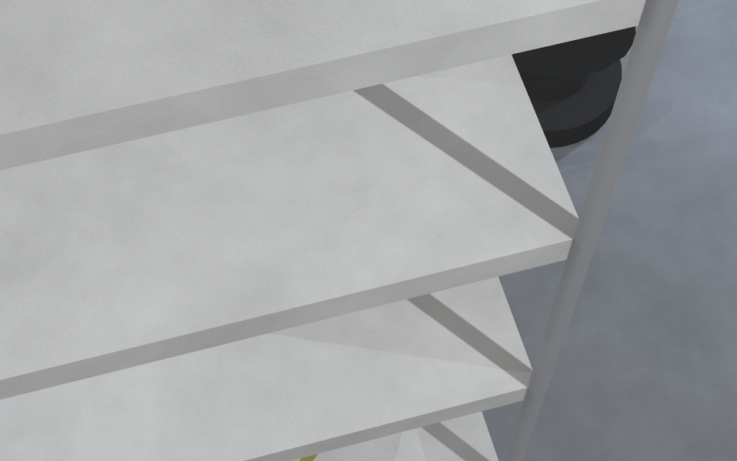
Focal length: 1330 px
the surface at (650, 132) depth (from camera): 1.147 m.
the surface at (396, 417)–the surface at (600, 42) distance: 0.46 m.
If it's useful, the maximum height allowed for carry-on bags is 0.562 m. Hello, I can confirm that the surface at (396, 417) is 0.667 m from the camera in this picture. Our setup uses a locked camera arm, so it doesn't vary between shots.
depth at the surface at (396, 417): 0.667 m.
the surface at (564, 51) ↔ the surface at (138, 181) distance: 0.556 m.
